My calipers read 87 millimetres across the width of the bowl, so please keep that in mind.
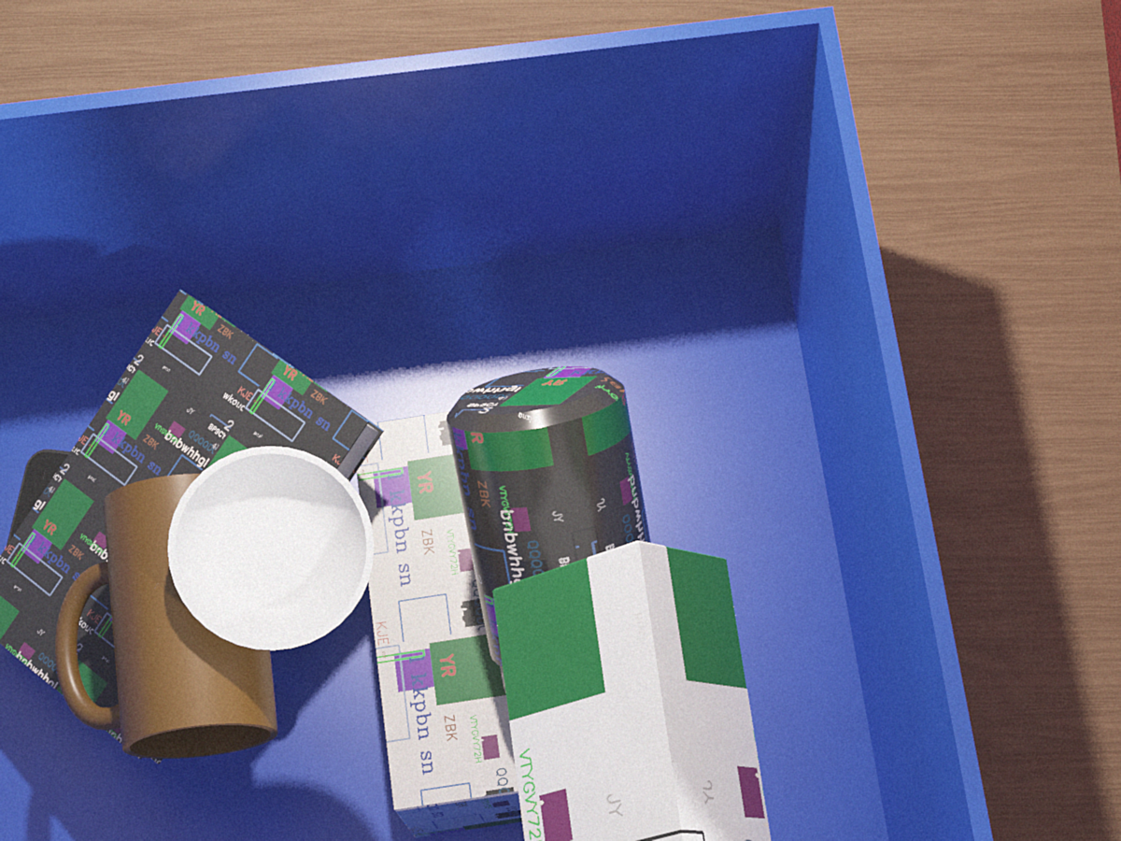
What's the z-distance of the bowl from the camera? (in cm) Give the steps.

Real size = 8.7 cm (from the question)
Endpoints: (168, 548), (373, 548)
Apparent size = 373 - 168 = 205 px
Focal length ≈ 2620 px
Depth = focal length × real size / apparent size = 2620 × 8.7 / 205 = 111.2 cm
